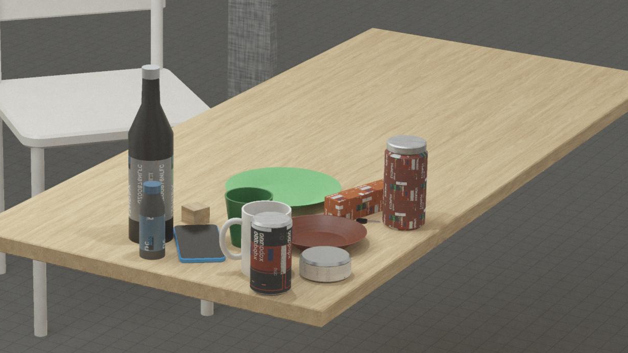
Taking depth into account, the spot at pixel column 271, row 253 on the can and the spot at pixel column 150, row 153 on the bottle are 0.31 metres apart.
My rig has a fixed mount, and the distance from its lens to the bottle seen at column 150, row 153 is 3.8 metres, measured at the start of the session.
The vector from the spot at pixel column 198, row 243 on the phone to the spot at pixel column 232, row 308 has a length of 1.31 metres.
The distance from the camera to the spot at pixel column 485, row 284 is 5.31 metres.
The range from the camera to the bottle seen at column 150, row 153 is 3.8 metres.
